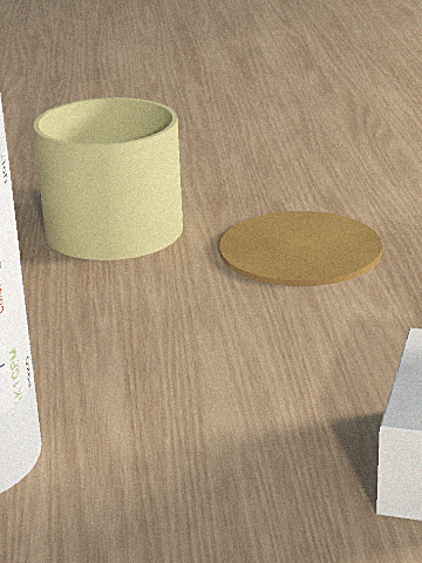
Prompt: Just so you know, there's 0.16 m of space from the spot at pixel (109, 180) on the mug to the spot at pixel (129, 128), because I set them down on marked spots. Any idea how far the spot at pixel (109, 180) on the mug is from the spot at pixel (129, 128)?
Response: 0.16 m.

